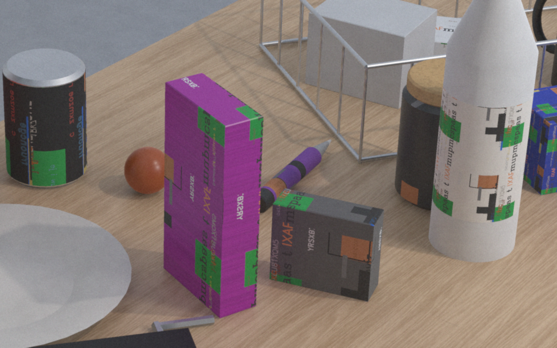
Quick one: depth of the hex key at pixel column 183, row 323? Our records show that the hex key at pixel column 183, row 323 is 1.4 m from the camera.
1.4 m
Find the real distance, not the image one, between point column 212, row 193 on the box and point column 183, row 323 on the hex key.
~0.1 m
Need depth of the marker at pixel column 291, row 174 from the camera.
~1.6 m
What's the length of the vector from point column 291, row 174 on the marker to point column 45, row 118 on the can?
~0.2 m
